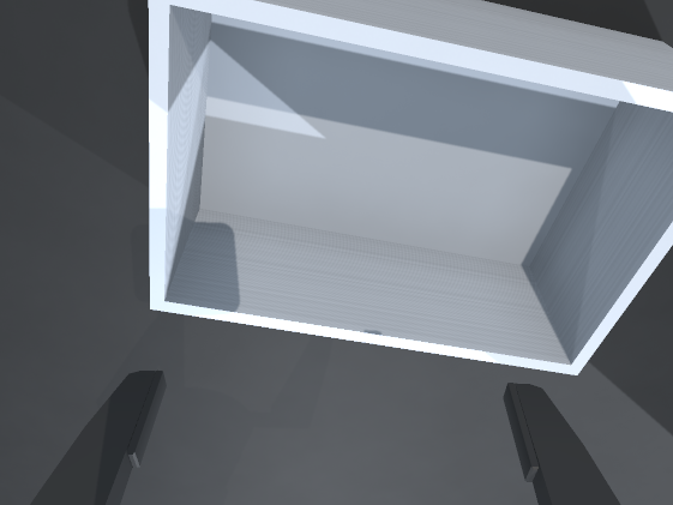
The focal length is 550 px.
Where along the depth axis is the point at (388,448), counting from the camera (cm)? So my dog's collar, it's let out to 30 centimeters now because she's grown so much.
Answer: 44.6 cm
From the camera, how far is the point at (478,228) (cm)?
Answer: 31 cm
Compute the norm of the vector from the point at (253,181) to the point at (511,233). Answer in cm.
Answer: 14.7 cm
